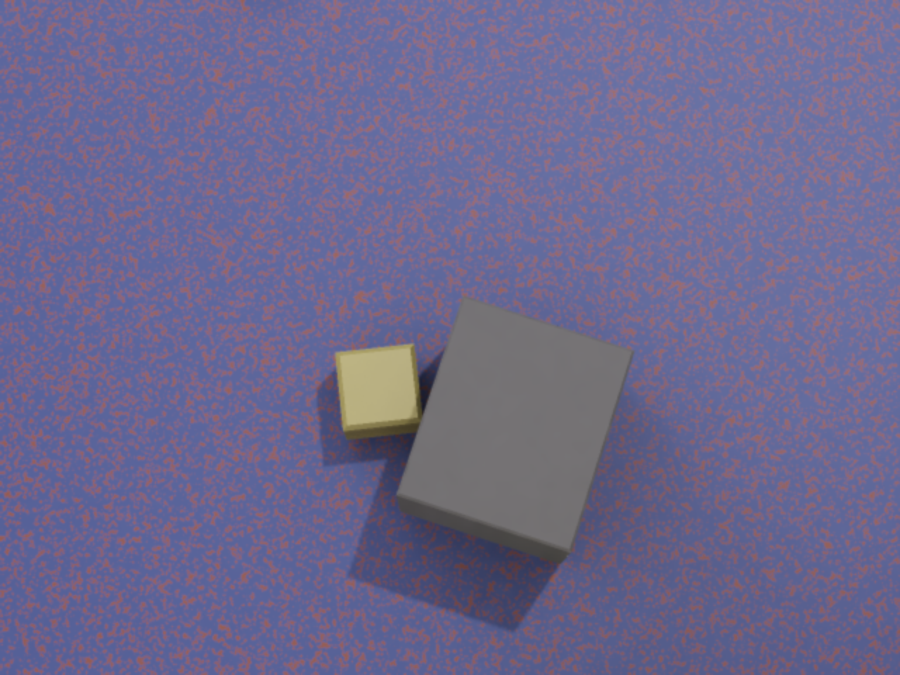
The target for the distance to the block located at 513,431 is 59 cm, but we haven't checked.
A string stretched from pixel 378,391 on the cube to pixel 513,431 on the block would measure 5.1 cm.
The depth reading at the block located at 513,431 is 53.5 cm.
